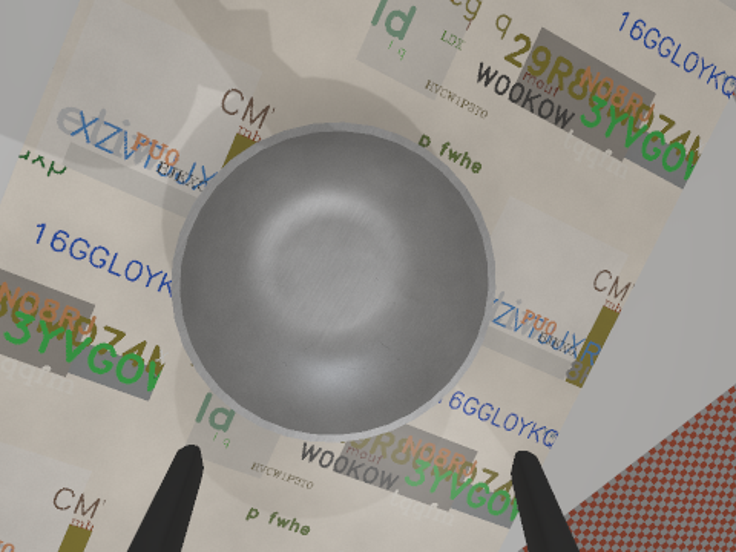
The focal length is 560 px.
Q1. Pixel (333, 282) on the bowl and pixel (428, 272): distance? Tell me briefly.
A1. Estimated: 4 cm.

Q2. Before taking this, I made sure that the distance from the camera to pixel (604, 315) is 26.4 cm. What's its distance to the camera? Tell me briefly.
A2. The camera is 26.4 cm from pixel (604, 315).

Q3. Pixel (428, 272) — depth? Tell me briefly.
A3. The depth is 23.8 cm.

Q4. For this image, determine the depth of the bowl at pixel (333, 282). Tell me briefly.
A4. It's 23.8 cm away.

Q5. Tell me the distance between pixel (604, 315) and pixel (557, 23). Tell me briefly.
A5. I get 13.1 cm.

